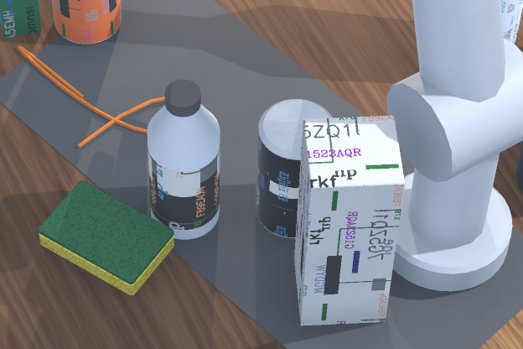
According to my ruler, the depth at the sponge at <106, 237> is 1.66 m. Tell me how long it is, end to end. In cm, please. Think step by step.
Depth = 166.0 cm (from the question)
Edges: (55, 208), (157, 265)
Apparent size = sqrt((157 - 55)**2 + (265 - 208)**2) = 117 px
Focal length ~ 1760 px
True size = depth * apparent size / focal length = 166.0 * 117 / 1760 = 11.0 cm
